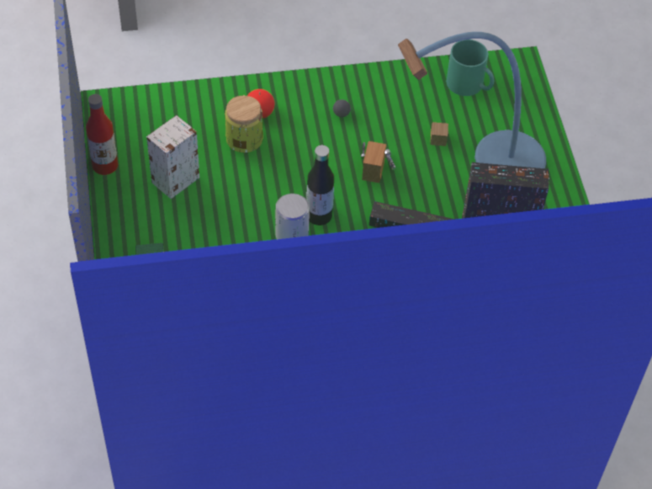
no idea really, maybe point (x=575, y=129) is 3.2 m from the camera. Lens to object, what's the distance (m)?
About 4.41 m.

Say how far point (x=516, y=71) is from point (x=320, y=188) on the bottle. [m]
About 0.5 m.

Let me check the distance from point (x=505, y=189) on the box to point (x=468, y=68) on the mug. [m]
About 0.44 m.

